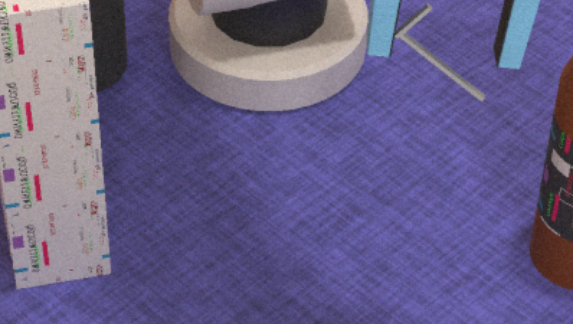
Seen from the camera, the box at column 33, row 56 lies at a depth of 884mm.
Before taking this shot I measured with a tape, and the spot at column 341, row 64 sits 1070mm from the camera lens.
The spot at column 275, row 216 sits 1012mm from the camera.
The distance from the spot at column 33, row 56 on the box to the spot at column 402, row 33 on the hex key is 208mm.
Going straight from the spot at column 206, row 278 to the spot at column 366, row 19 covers 220mm.
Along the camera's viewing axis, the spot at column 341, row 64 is 1070mm out.
